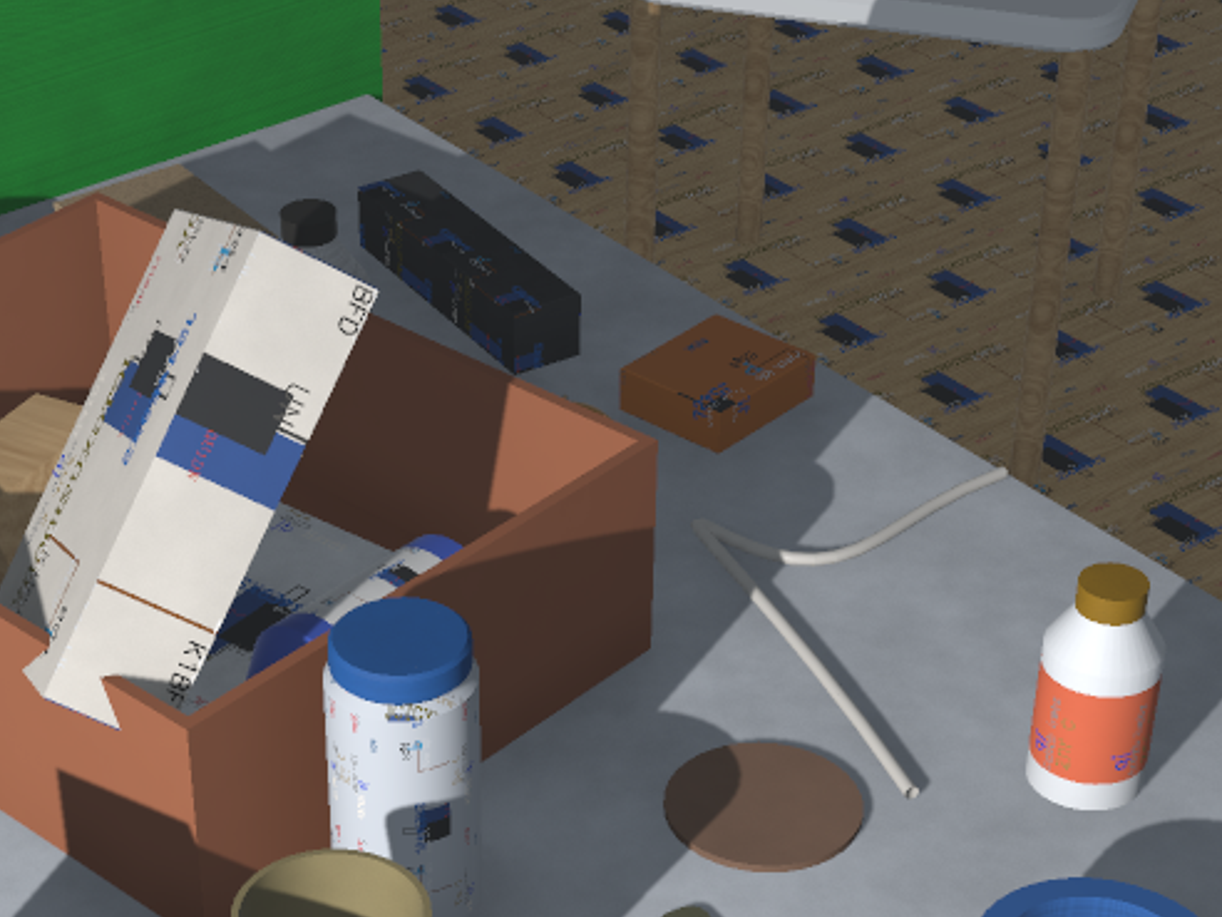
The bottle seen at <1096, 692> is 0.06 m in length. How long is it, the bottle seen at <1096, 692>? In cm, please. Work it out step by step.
Real size = 6.0 cm (your figure)
So the length is 6.0 cm.
